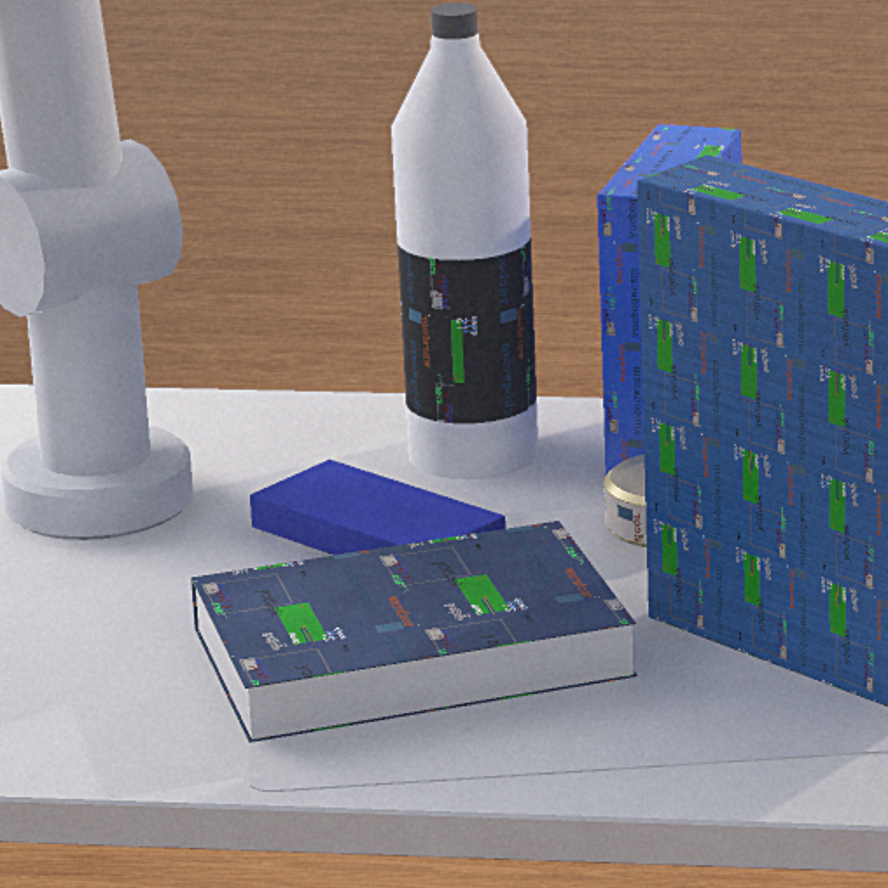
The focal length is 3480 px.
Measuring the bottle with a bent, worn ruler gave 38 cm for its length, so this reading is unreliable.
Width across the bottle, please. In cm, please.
9
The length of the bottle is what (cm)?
32
